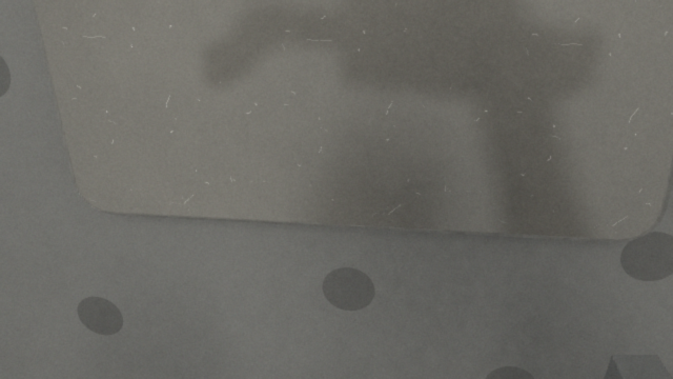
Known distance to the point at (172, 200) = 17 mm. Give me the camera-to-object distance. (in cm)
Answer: About 16.9 centimeters, going by the photo. Is 17 mm a typo?
